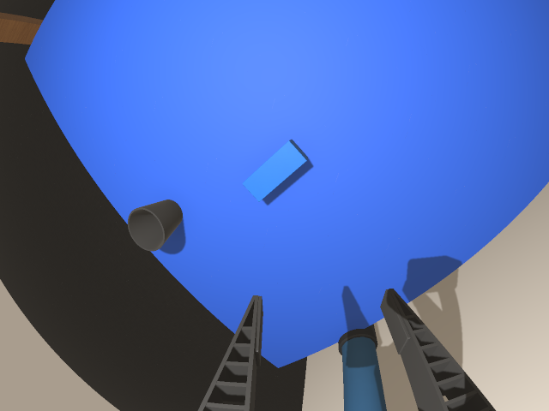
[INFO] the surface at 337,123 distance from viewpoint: 38.4 cm
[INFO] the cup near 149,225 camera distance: 45.3 cm
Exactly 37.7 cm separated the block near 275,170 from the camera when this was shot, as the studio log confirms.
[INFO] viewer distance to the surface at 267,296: 50.5 cm
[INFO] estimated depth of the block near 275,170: 37.7 cm
